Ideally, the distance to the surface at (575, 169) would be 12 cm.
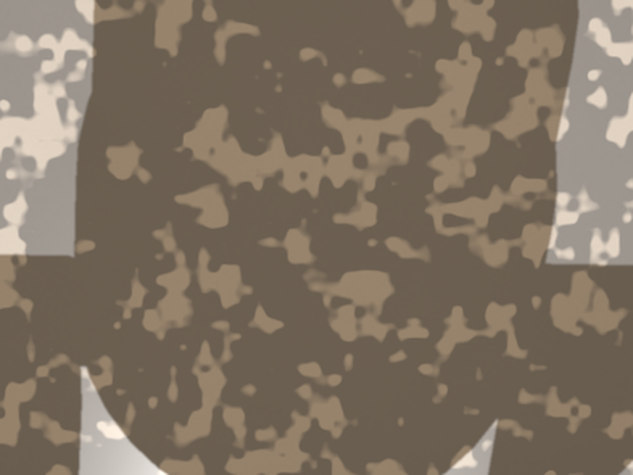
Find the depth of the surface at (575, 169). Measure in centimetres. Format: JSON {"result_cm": 14.2}
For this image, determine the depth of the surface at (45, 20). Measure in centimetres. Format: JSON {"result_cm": 13.6}
